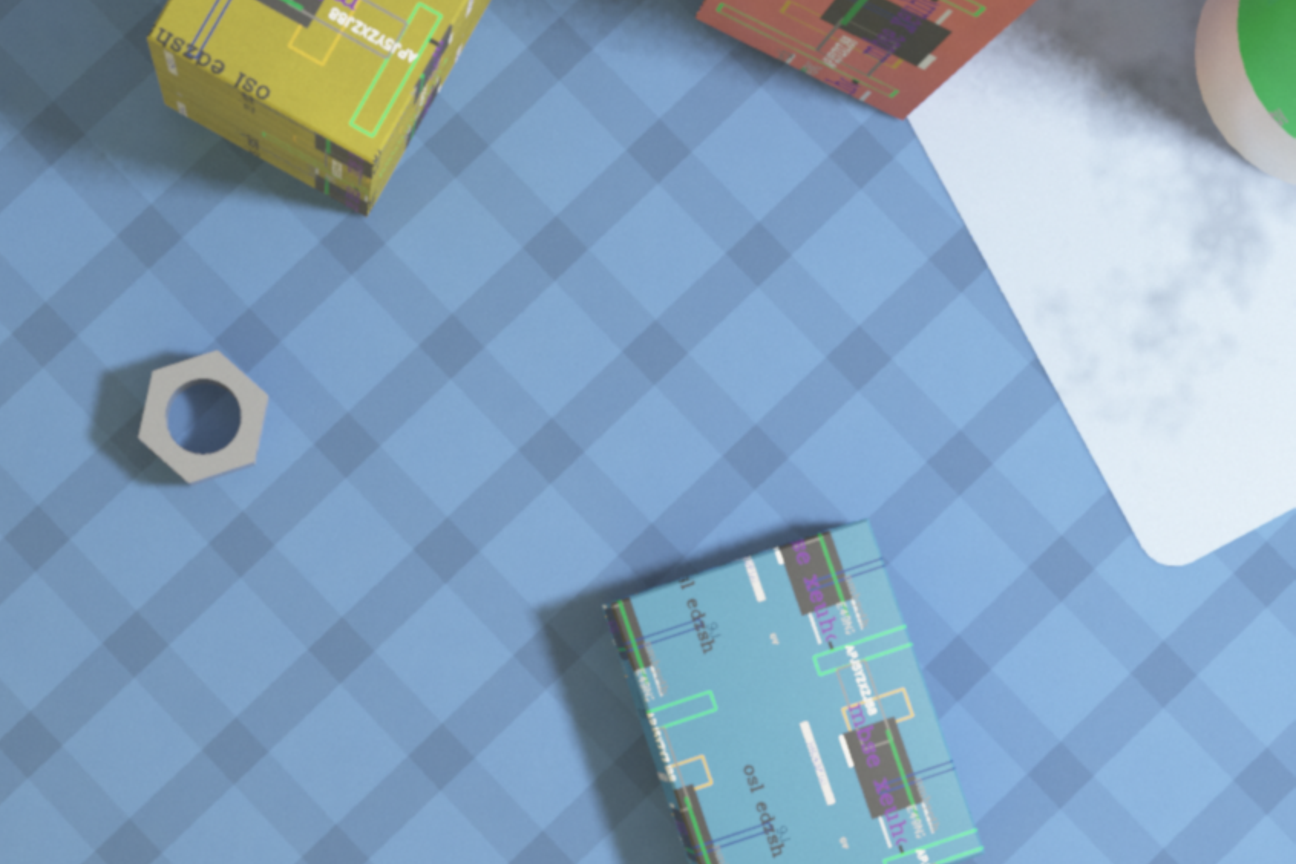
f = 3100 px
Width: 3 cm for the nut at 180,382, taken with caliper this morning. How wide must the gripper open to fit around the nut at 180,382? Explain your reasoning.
Physical span = 3.0 cm, as given
No estimate is needed, so the answer is 3.0 cm.
